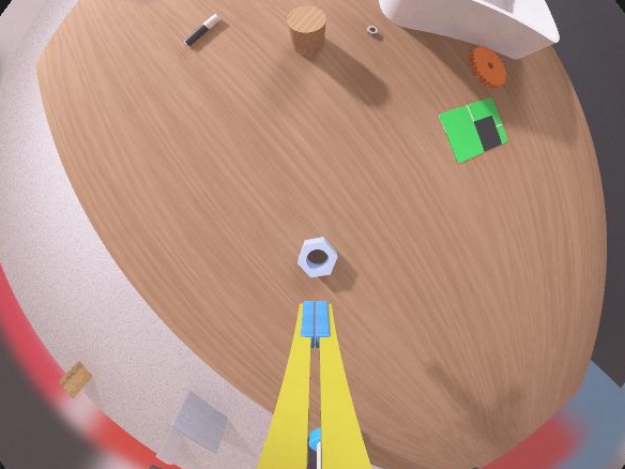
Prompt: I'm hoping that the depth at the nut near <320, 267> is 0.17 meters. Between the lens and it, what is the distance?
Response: 0.225 meters.

